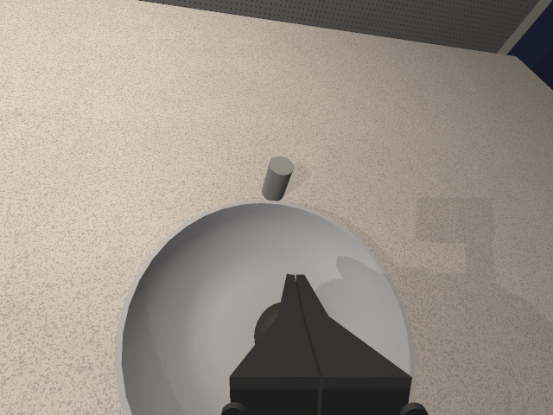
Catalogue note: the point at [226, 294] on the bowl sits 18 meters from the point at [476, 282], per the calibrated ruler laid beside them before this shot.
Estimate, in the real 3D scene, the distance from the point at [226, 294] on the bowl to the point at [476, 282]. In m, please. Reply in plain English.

I think there's been a mix-up: it looks like 0.217 meters, not 18 meters.

